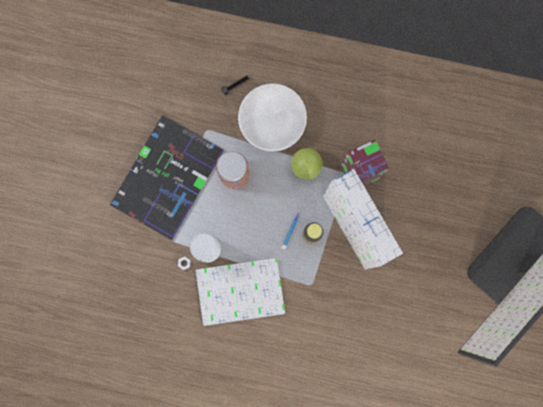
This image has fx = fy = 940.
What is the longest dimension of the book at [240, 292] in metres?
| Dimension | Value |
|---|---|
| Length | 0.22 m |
0.22

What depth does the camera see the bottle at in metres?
2.42

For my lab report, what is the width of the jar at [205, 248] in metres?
0.08

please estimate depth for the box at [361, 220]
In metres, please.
2.21

